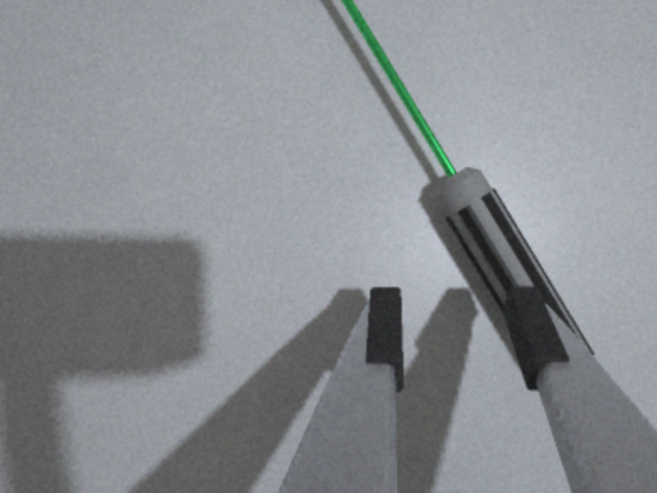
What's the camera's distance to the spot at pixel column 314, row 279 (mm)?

143 mm

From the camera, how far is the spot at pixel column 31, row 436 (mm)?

140 mm

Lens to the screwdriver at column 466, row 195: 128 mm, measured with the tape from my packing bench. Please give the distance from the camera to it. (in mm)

128 mm

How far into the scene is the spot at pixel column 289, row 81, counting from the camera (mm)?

145 mm

